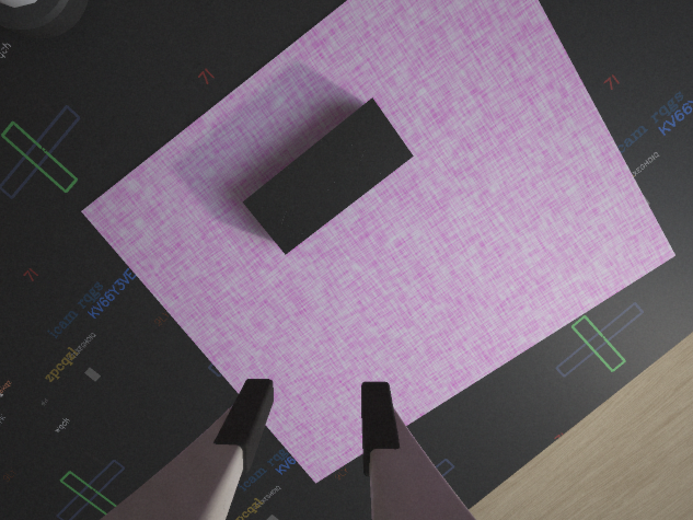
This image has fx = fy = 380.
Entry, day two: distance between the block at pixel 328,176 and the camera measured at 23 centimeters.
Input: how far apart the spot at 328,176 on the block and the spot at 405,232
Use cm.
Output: ~6.9 cm
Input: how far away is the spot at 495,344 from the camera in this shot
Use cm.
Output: ~28.1 cm
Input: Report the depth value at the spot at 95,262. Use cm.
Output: ~26.4 cm
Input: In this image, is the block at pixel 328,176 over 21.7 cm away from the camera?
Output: yes
